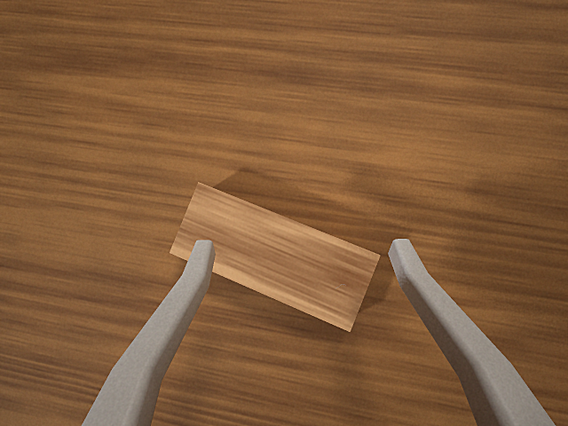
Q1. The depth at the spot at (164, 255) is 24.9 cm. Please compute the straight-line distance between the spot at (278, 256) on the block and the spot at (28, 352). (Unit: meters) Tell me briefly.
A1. Straight line: 0.242 m.

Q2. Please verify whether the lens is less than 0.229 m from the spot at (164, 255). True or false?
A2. False.

